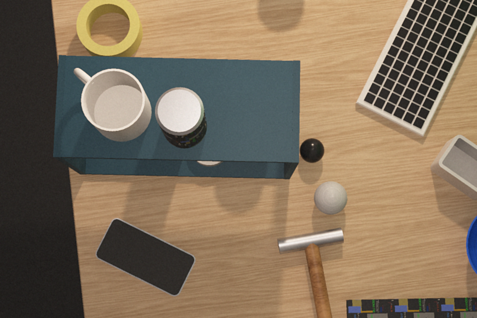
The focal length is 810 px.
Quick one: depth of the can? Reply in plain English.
The distance from the camera to the can is 1086 mm.

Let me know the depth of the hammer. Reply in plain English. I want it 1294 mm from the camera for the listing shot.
Along the camera's viewing axis, the hammer is 1365 mm out.

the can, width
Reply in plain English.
The span of the can from edge to edge is 63 mm.

